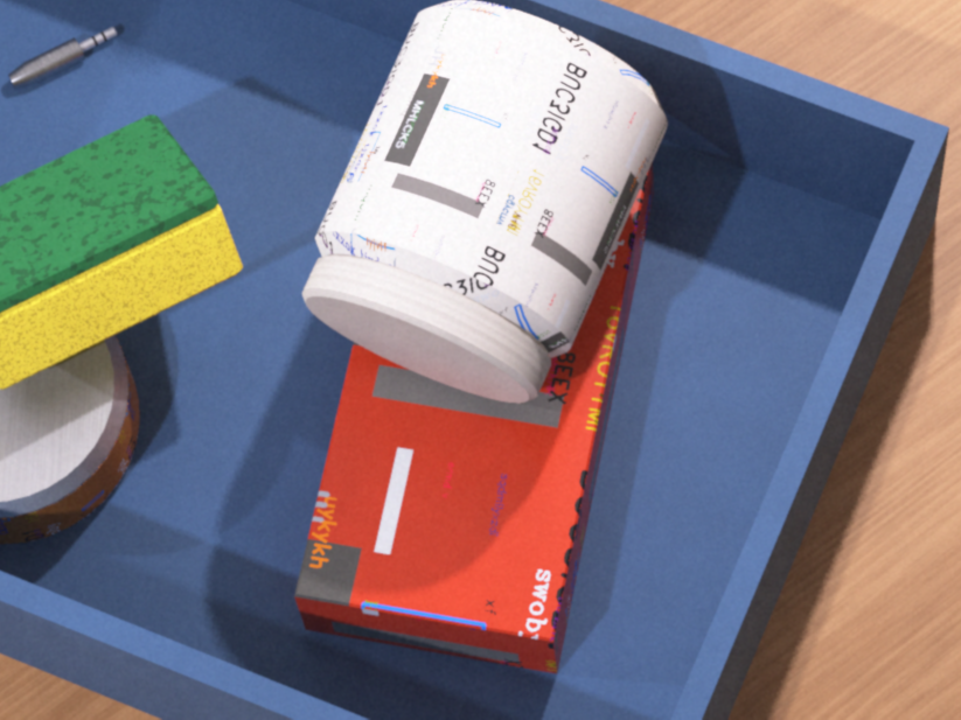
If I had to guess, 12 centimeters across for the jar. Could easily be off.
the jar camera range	113 centimeters
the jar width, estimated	9 centimeters
